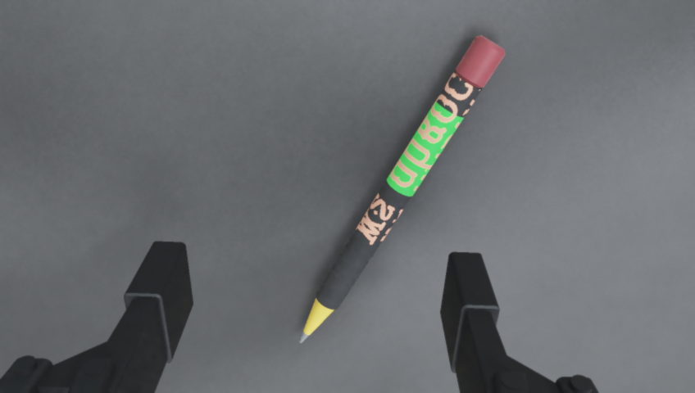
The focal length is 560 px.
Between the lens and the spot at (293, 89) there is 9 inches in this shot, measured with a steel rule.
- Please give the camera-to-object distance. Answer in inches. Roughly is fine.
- 9 inches from the camera.
